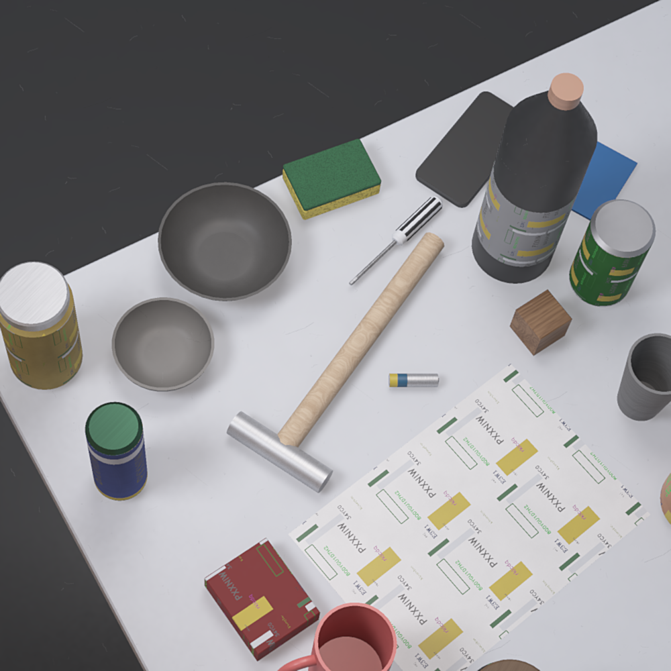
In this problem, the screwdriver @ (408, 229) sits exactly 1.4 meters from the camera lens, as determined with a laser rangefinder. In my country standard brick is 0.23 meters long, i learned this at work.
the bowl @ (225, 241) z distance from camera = 1.39 meters.
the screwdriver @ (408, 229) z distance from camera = 1.4 meters.
